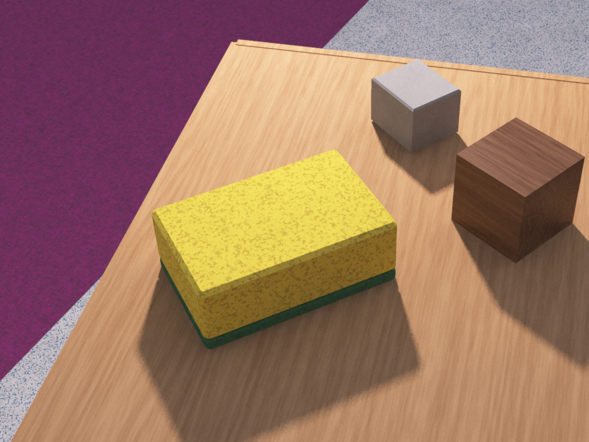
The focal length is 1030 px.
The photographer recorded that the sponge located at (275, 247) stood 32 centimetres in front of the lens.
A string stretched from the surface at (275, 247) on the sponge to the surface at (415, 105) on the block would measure 9.3 centimetres.
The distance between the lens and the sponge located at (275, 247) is 32 centimetres.
